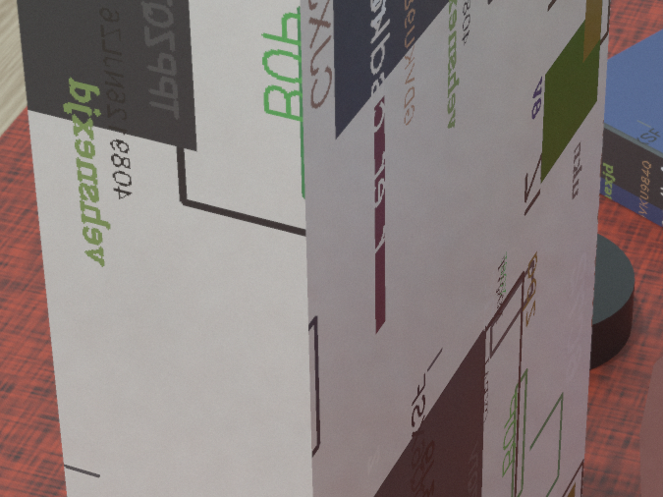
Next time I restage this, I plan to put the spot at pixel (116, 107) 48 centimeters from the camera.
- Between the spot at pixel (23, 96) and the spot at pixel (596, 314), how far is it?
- Approx. 179.2 centimeters
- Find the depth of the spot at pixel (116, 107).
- Approx. 47.6 centimeters
